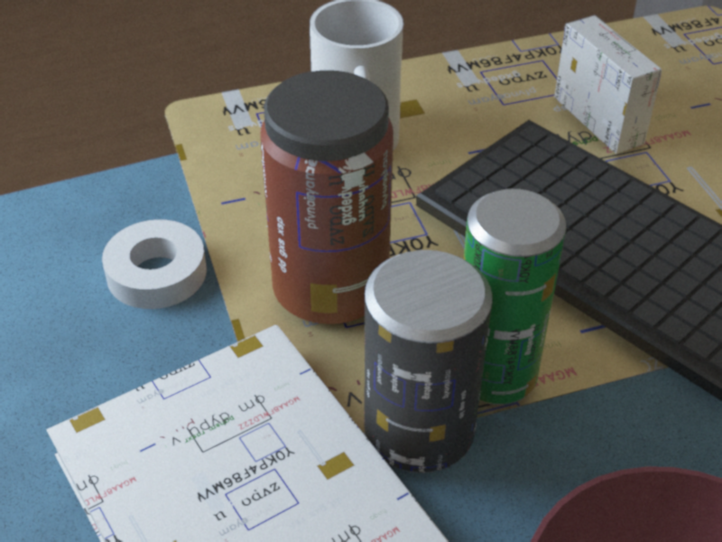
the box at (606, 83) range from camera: 80.6 centimeters
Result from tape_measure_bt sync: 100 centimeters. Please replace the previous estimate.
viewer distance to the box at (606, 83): 100 centimeters
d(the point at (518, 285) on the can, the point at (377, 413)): 13.1 centimeters
